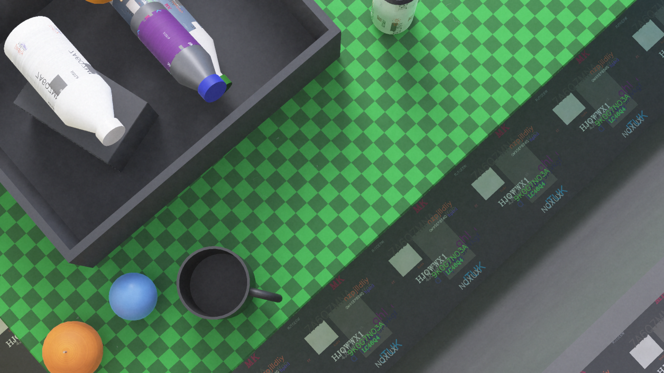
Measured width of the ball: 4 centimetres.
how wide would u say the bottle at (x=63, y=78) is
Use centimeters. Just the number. 4.6
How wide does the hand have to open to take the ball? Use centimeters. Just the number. 4
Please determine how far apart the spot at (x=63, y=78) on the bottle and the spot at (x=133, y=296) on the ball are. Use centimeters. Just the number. 19.2
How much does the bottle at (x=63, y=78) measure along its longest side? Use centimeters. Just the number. 12.4
